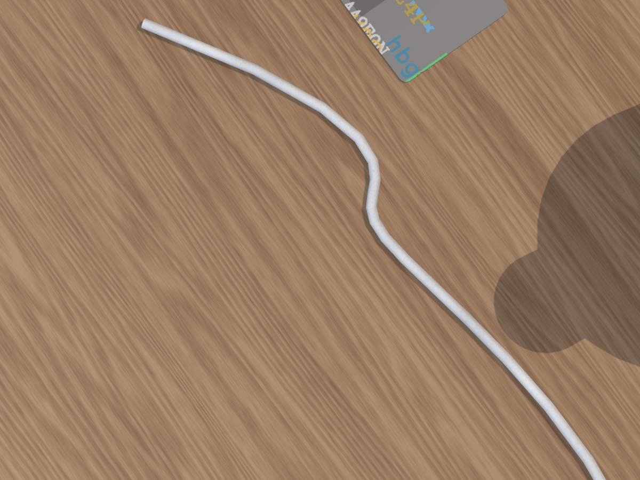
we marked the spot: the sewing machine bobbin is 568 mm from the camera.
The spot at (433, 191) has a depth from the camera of 685 mm.
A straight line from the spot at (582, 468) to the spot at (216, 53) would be 221 mm long.
